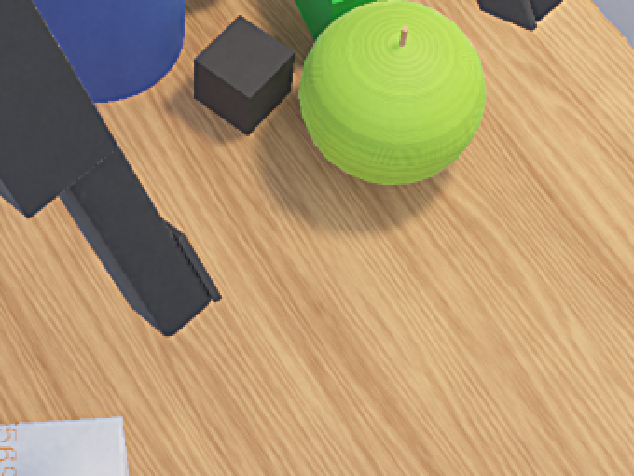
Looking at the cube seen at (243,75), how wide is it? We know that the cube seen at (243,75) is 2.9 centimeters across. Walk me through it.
Real size ≈ 2.9 cm (your figure)
There's nothing to calculate: the width is 2.9 cm.
